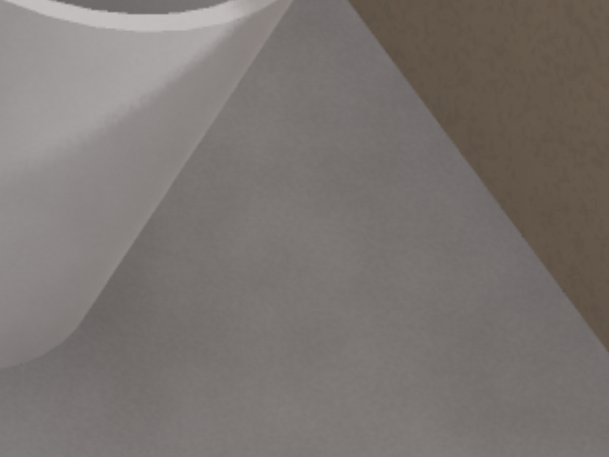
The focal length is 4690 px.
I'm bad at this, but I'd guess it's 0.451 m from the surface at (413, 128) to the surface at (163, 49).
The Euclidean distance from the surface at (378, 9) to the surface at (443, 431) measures 0.082 m.
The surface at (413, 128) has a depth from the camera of 0.728 m.
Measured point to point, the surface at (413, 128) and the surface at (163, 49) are 0.126 m apart.
